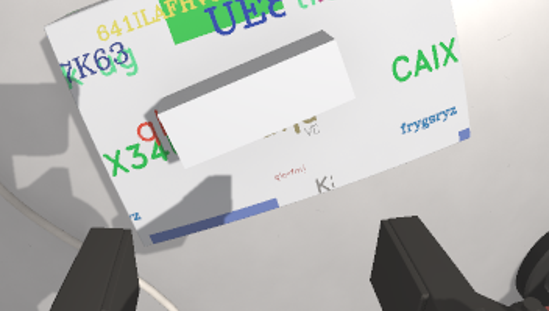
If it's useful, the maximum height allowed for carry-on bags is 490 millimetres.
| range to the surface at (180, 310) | 349 millimetres |
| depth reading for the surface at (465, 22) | 281 millimetres |
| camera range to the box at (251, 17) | 213 millimetres |
